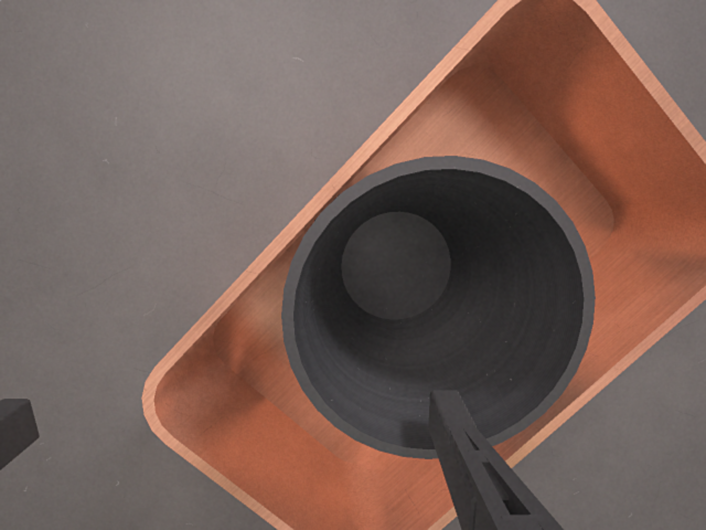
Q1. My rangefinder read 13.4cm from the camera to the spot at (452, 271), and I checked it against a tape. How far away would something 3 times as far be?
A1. 40.2cm

